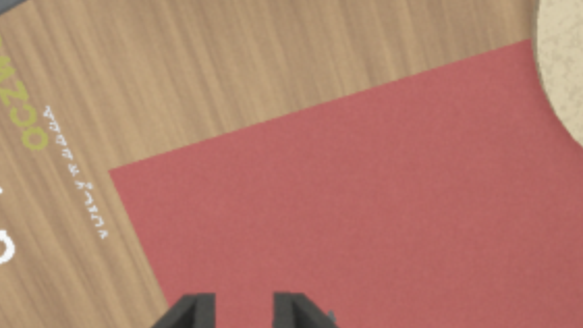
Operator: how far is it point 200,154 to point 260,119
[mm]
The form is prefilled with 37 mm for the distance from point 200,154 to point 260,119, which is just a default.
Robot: It comes to 18 mm.
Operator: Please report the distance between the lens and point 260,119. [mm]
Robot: I'd estimate 226 mm.
